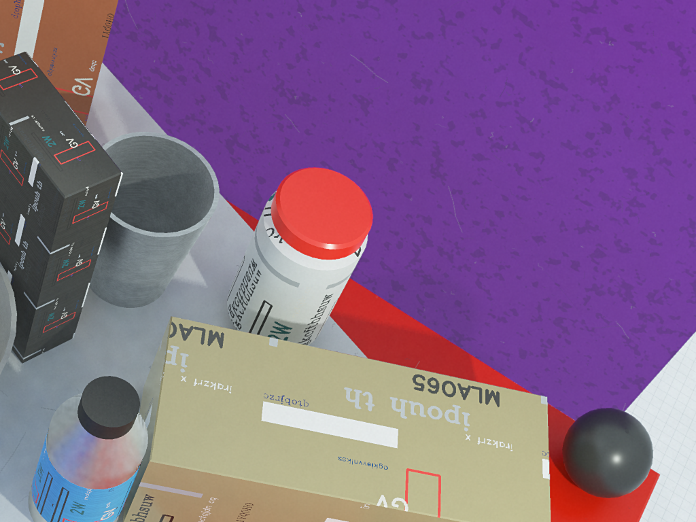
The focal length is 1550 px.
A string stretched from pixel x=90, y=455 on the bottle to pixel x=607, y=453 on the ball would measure 331 millimeters.
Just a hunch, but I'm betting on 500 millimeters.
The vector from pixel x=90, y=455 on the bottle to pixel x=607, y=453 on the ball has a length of 331 millimeters.
